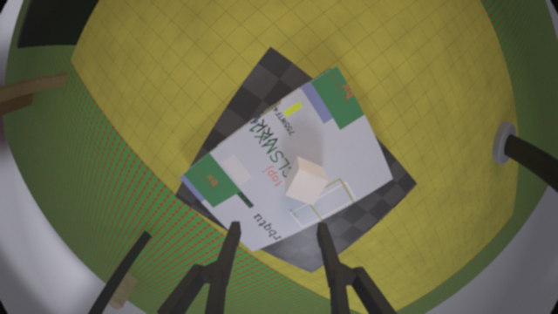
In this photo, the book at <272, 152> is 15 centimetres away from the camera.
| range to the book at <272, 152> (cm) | 15 |
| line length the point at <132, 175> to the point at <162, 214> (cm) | 25 |
